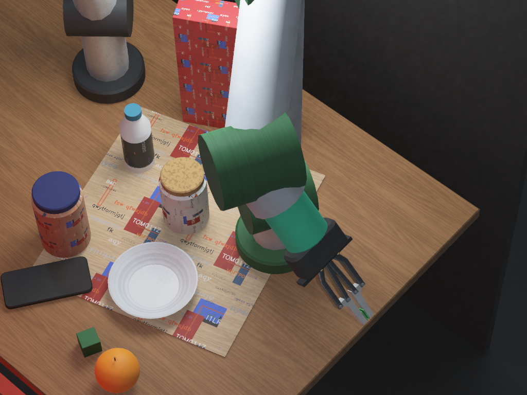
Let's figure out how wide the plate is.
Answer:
About 0.15 m across.
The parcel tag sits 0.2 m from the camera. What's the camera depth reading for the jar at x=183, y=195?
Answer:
It's roughly 2.6 m from the lens.
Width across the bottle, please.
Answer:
It measures about 0.05 m.
